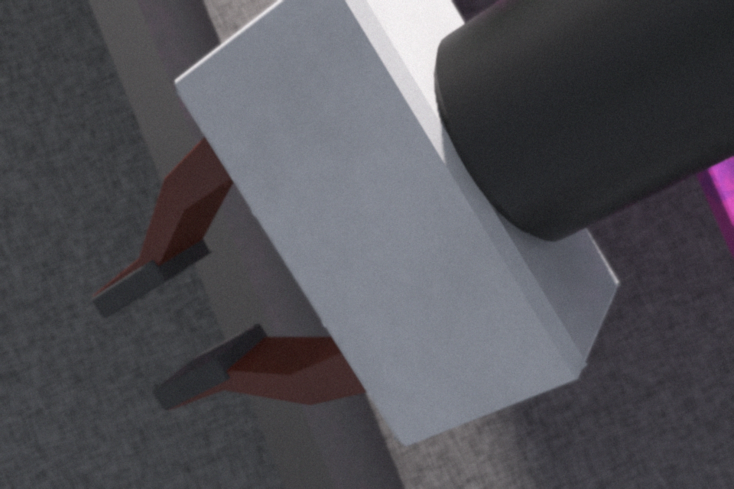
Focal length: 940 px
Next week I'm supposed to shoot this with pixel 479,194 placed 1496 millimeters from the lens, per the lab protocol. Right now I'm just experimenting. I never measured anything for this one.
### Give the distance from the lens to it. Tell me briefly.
Around 212 millimeters.

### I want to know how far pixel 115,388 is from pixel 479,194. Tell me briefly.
roughly 1122 millimeters

